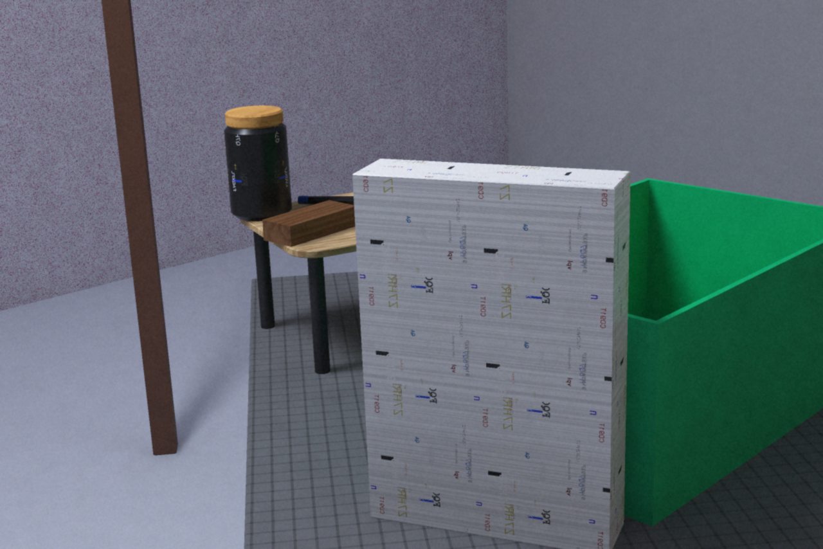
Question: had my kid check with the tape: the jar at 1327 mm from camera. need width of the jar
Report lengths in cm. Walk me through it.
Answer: Distance from the camera = 132.7 cm (from the question)
Edges: (227, 165), (288, 161)
Size in the image = sqrt((288 - 227)^2 + (165 - 161)^2) = 61 px
Focal length ≈ 1210 px
Physical size = distance from the camera * size in the image / focal length = 132.7 * 61 / 1210 = 6.7 cm
